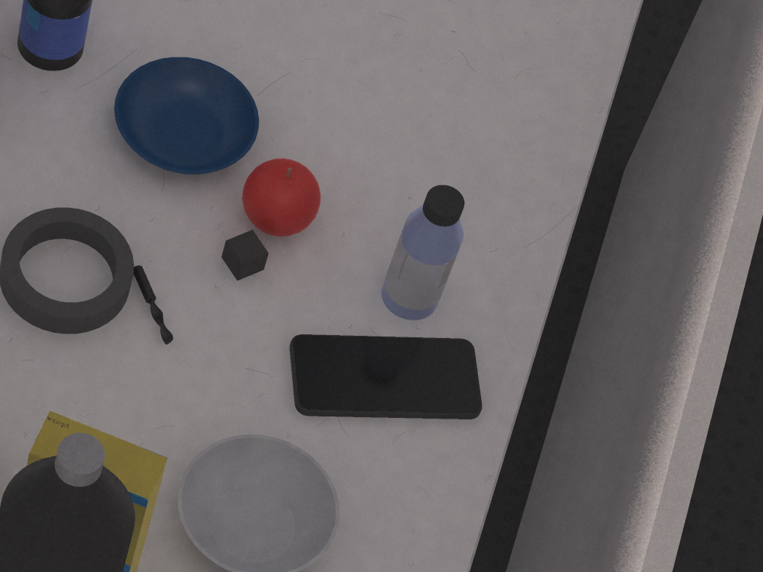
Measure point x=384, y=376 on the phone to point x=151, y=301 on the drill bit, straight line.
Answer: 0.19 m
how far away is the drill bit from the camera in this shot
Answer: 2.2 m
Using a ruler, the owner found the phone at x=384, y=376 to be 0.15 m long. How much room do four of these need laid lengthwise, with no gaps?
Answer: 0.6 m
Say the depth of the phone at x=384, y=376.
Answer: 2.21 m
